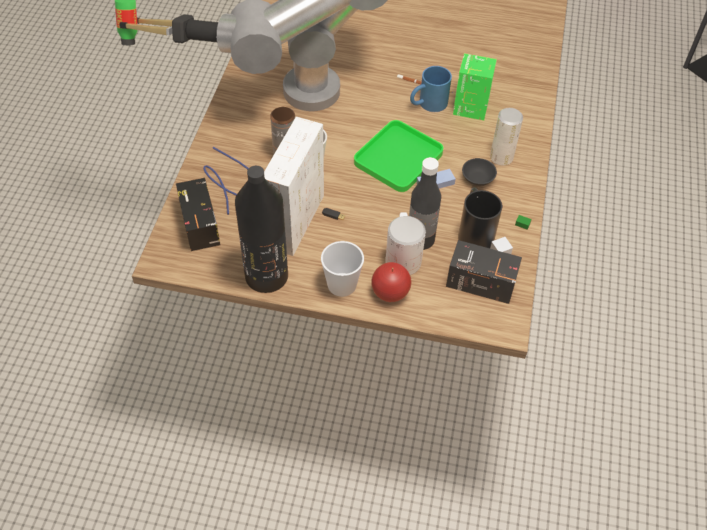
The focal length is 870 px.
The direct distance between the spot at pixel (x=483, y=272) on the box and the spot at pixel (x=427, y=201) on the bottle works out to 0.6 ft.
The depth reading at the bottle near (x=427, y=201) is 5.6 ft.
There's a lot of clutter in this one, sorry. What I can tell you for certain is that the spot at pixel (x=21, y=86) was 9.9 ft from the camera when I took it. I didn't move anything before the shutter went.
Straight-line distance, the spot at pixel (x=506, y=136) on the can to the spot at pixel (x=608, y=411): 2.9 ft.
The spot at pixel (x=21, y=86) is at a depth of 9.9 ft.
